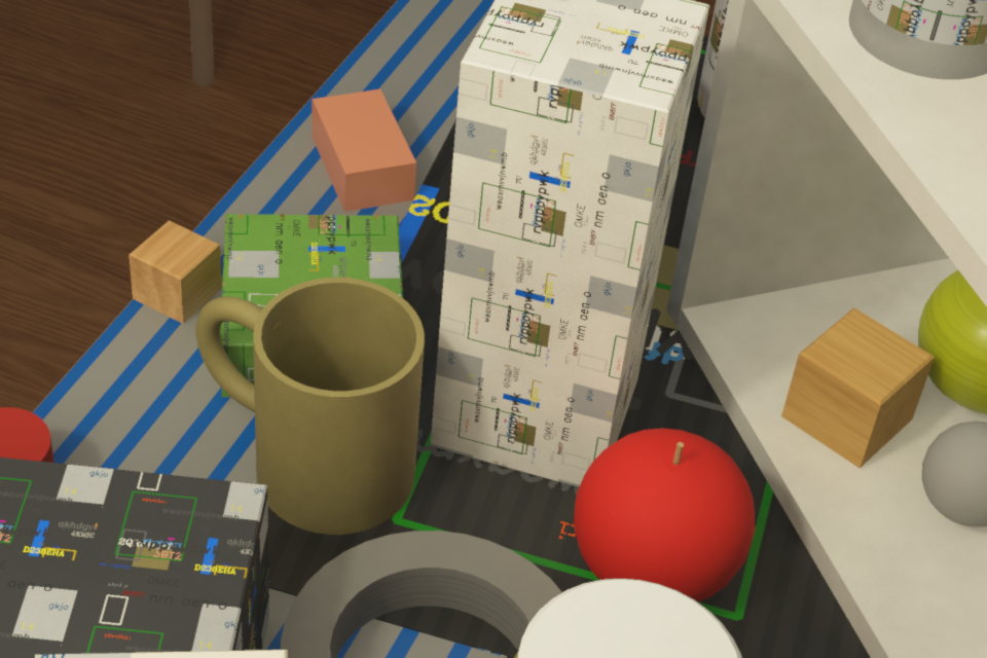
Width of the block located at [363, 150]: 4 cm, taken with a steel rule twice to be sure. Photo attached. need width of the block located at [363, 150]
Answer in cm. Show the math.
Real span ~ 4.0 cm (given)
Answer: 4.0 cm
